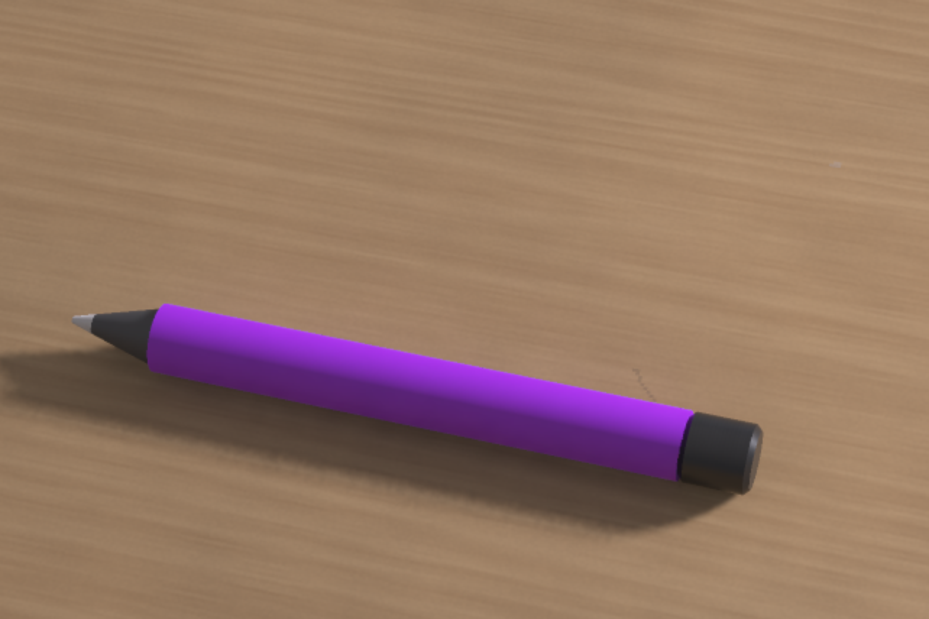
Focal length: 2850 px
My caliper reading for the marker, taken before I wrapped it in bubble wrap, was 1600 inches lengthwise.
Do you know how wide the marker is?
0.5 inches.

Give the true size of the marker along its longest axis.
About 5 inches, going by the photo. Is 1600 inches a typo?

